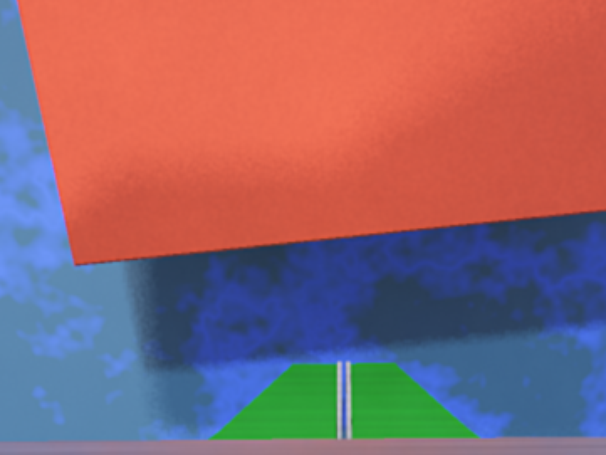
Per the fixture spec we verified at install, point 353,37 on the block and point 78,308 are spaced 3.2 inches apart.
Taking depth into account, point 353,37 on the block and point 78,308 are 3.2 inches apart.
